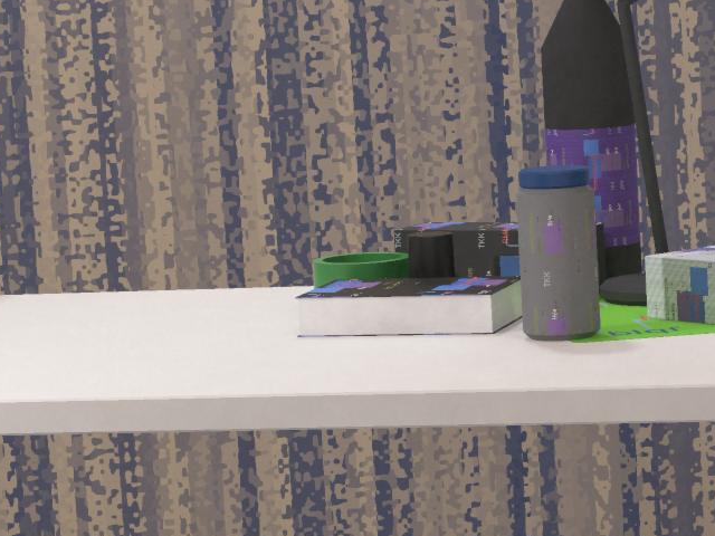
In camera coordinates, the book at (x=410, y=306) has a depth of 2.99 m.
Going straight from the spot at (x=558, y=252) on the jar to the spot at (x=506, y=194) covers 2.65 m.
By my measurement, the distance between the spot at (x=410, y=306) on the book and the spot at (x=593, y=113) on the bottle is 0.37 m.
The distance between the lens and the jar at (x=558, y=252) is 3.07 m.
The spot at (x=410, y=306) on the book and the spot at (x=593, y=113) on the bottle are 0.37 m apart.
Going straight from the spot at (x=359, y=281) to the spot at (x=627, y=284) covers 0.27 m.
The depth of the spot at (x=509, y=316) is 3.22 m.
